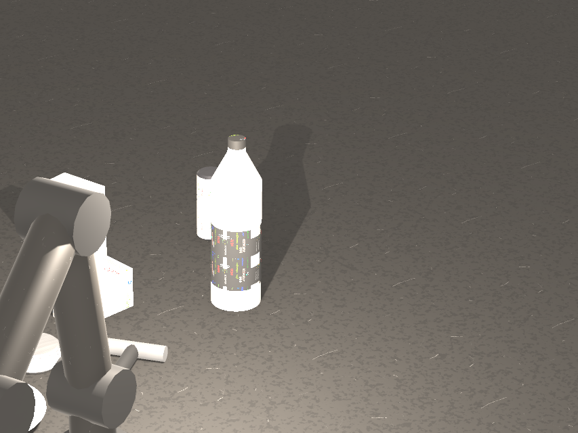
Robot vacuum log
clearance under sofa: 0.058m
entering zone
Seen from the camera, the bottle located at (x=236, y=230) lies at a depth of 3.1m.
